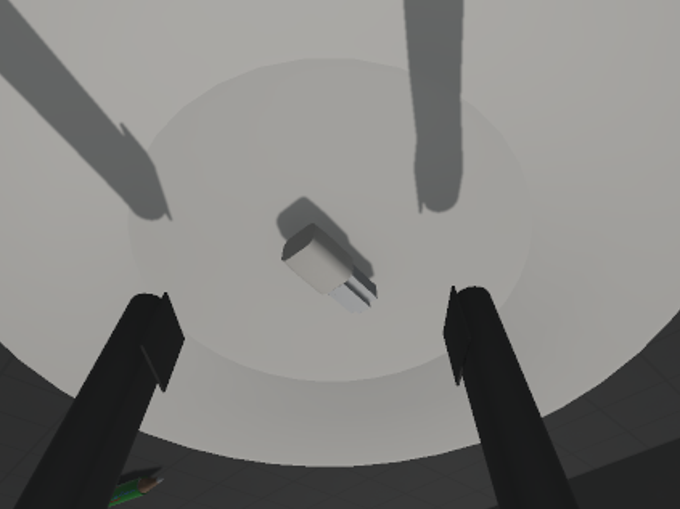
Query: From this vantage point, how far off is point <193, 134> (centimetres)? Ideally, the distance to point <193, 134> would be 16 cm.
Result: 11.7 cm
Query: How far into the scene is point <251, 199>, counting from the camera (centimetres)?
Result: 13.1 cm
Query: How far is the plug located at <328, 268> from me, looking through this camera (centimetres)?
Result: 13.2 cm
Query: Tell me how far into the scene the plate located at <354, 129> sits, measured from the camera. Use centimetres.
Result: 11.7 cm
